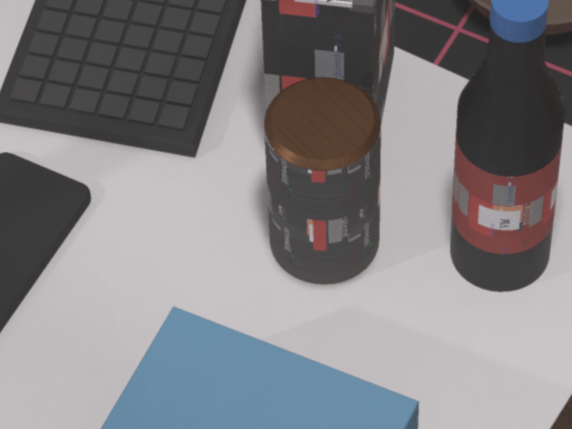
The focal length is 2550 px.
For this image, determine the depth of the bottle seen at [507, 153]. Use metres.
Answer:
about 1.4 m
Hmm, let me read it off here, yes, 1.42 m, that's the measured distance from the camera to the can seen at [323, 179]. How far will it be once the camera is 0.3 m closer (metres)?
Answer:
1.12 m
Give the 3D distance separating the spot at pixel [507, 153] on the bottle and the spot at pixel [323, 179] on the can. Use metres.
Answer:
about 0.1 m
